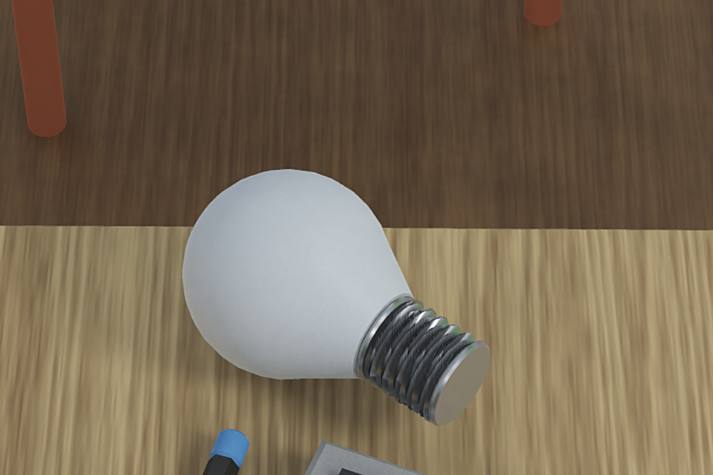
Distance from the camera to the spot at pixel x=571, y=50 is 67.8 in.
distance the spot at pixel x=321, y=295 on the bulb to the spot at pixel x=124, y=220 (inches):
41
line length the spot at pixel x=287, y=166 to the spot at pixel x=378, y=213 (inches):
2.6
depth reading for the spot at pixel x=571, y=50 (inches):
67.8
